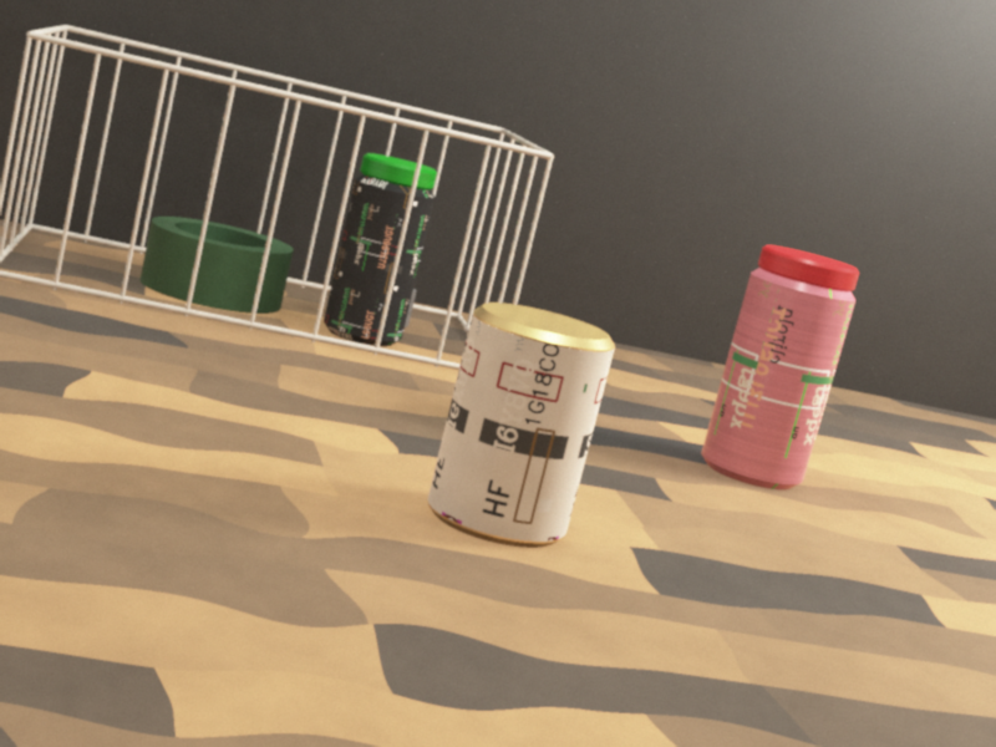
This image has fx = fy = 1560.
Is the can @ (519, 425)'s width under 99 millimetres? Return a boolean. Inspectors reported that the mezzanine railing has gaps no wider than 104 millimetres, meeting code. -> True
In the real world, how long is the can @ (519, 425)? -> About 121 millimetres
